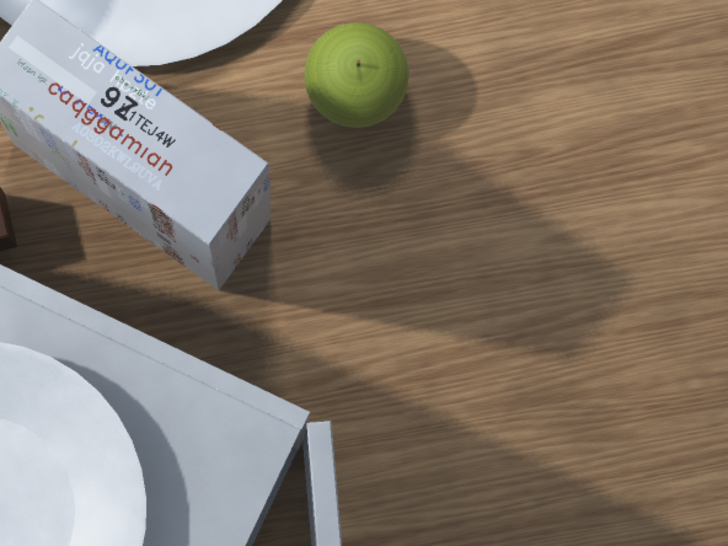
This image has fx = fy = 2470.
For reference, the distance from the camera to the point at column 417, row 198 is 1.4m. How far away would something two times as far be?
2.8m
